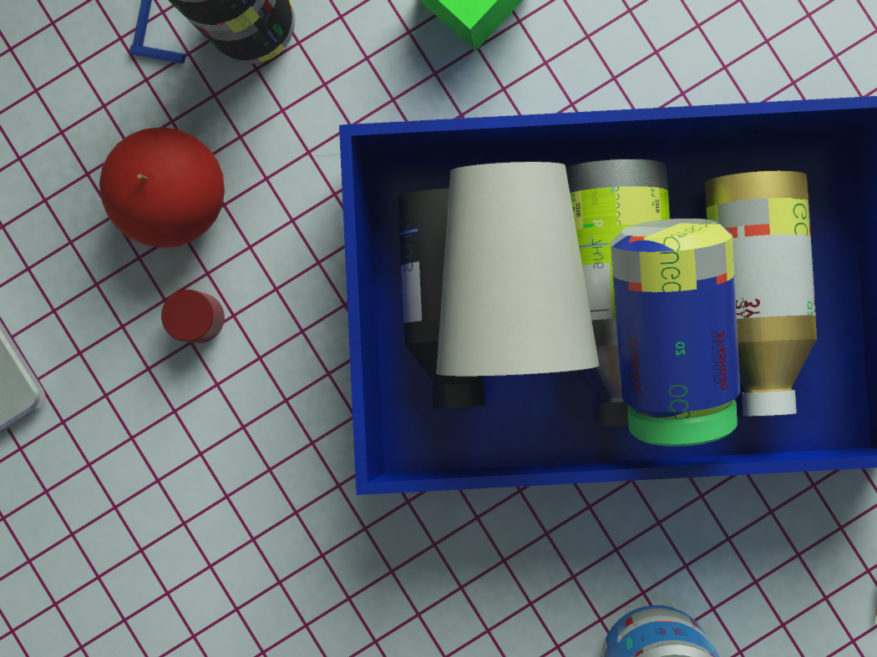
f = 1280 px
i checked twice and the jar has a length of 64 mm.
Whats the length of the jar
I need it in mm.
64 mm
